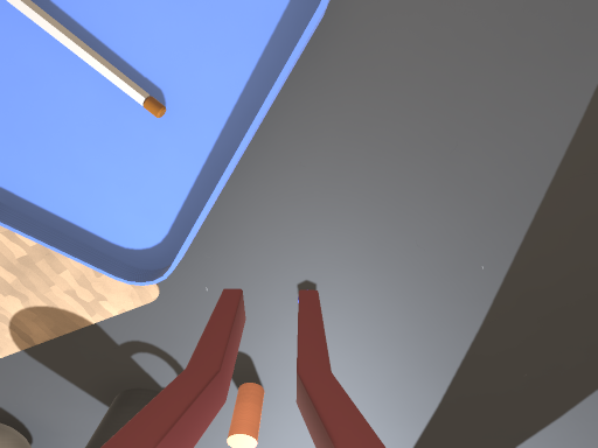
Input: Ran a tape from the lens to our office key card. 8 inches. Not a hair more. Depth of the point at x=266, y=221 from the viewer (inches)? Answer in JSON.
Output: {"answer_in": 8.4}
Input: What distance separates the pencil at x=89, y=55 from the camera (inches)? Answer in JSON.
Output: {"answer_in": 6.1}
